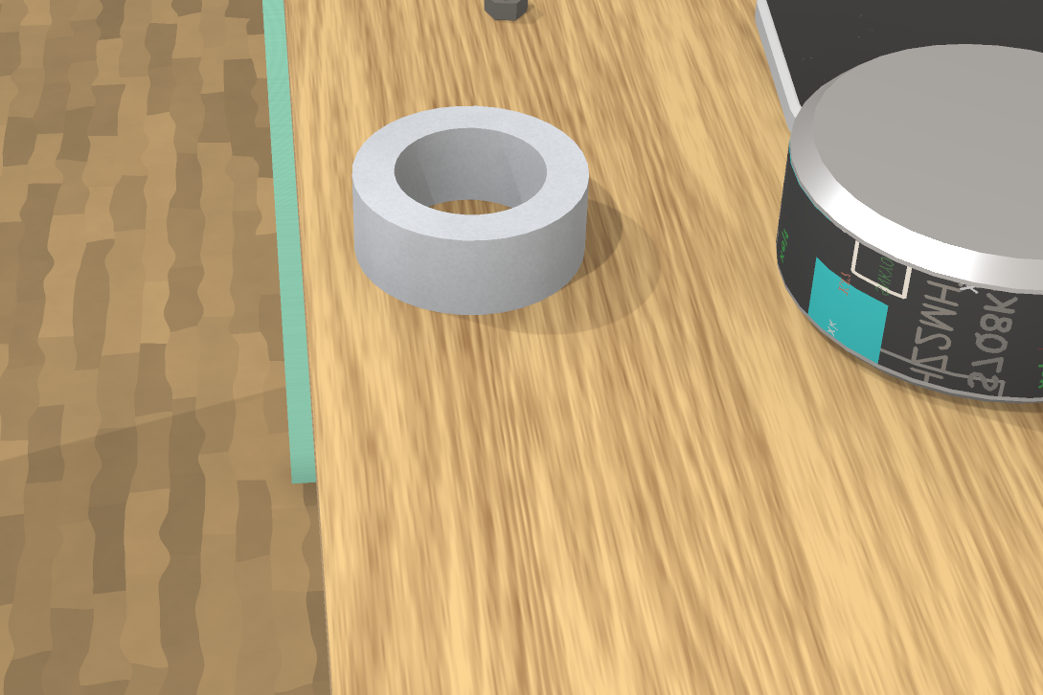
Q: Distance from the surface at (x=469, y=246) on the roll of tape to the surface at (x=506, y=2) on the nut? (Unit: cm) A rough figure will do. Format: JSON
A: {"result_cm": 12}
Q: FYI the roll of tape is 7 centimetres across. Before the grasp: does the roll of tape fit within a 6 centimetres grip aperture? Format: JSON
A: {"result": false}
